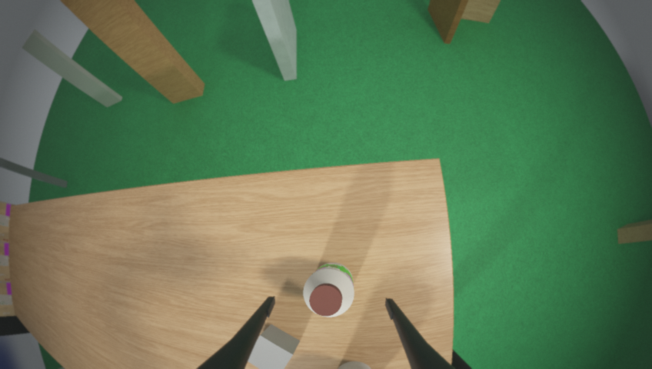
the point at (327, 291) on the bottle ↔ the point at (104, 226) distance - 20 inches
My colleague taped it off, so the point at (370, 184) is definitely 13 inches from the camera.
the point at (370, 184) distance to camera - 13 inches
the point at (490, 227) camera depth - 44 inches
